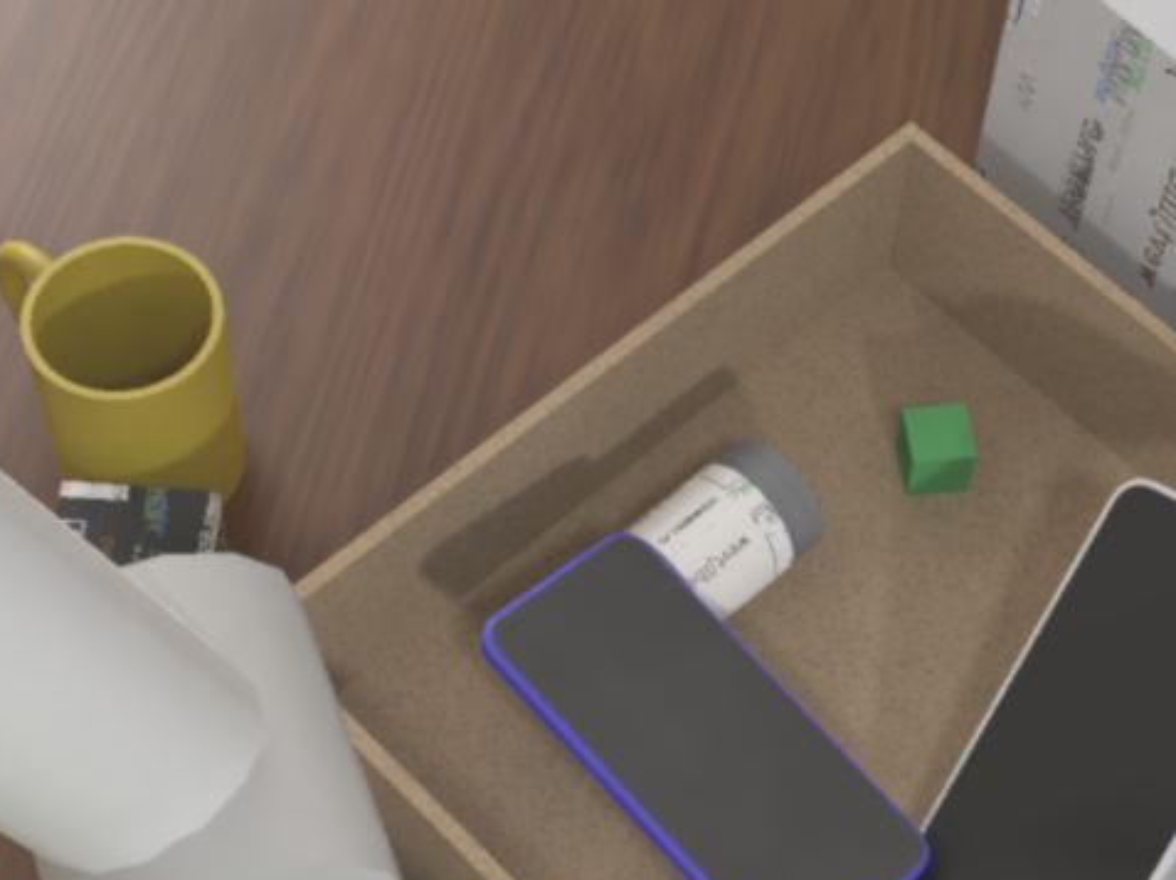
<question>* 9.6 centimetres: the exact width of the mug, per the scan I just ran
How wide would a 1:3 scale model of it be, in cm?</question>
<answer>That comes to 3.2 cm.</answer>
